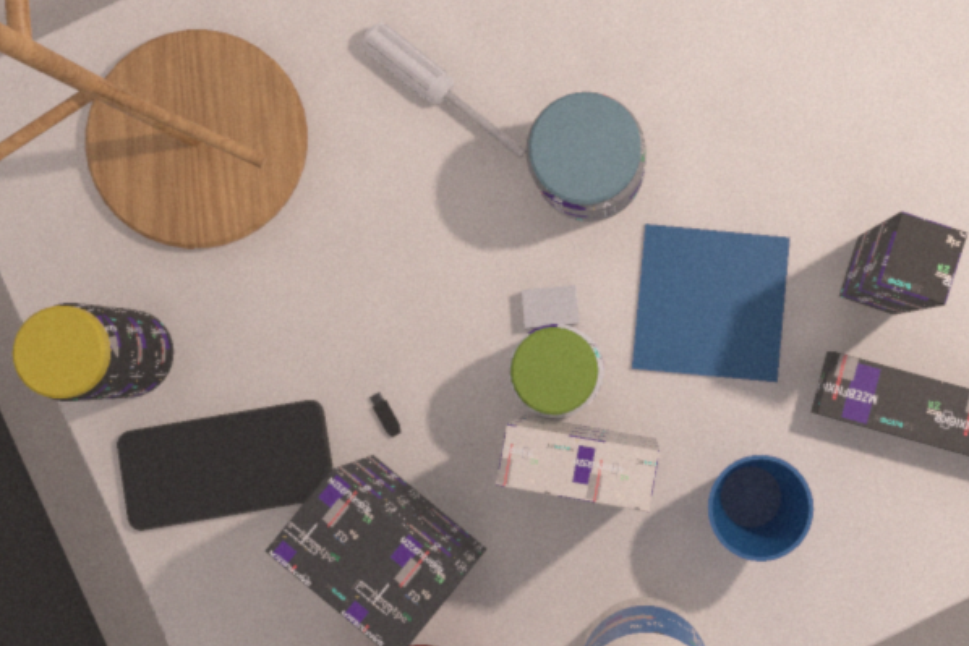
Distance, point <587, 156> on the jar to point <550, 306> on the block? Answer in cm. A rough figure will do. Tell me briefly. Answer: It's about 13 cm.
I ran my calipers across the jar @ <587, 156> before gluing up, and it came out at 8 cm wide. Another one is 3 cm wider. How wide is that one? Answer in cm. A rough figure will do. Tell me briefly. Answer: It works out to 11 cm.
